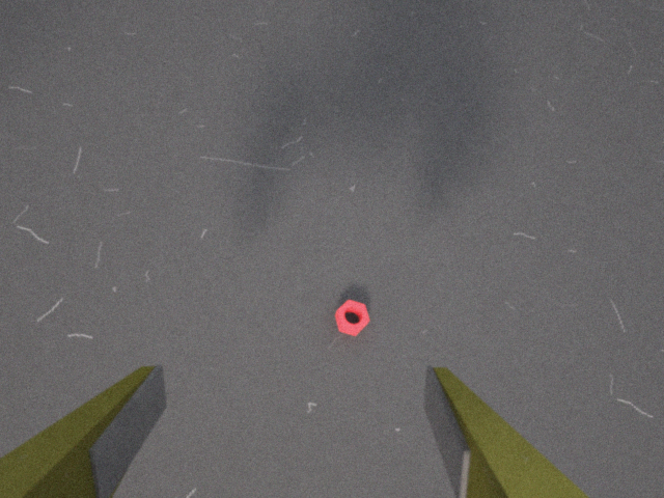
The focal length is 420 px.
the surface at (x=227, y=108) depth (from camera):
24.1cm
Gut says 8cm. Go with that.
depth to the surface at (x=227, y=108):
24.1cm
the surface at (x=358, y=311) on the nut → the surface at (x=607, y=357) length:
12.4cm
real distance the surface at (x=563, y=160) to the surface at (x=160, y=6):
27.9cm
